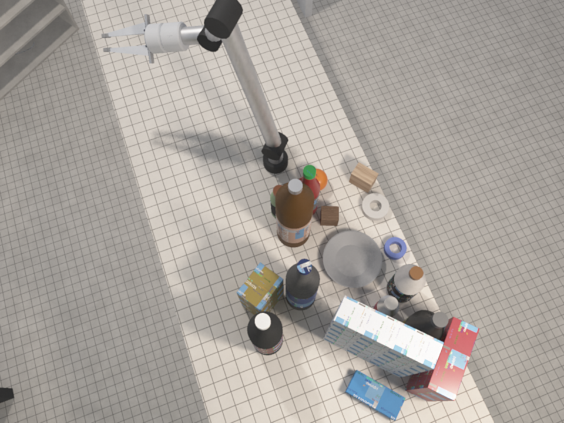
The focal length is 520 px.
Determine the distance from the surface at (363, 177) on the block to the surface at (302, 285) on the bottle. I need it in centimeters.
40.1
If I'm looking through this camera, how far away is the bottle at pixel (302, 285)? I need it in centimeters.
110.8
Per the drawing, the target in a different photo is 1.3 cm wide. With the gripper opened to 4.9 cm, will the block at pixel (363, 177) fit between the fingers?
no
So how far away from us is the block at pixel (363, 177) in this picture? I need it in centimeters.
137.5
